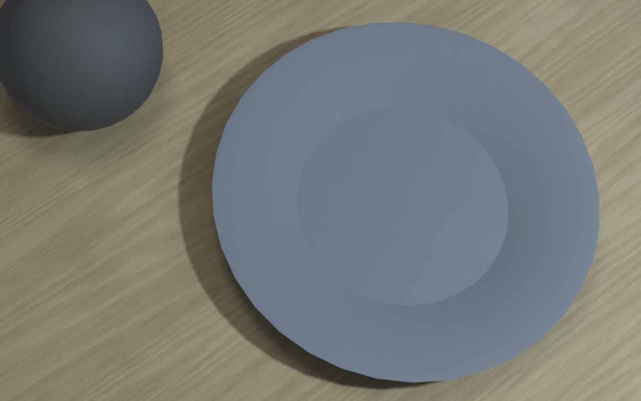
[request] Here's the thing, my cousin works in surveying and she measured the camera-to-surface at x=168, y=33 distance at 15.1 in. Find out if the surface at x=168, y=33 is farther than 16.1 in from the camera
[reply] no
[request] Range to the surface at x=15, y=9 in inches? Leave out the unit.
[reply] 13
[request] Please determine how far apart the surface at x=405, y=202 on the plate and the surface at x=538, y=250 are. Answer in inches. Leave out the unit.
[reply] 1.8
